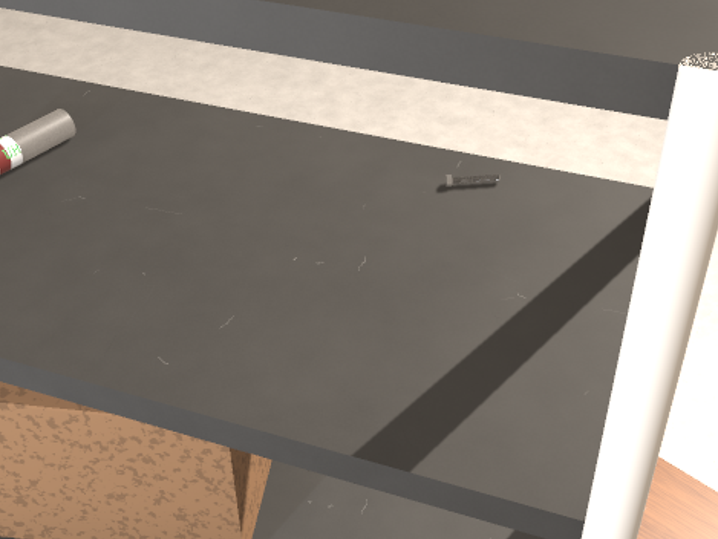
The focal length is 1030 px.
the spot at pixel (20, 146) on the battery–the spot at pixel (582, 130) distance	107.7 inches
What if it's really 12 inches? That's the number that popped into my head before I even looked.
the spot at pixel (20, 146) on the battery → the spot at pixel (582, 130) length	107.7 inches
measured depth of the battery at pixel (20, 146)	18 inches
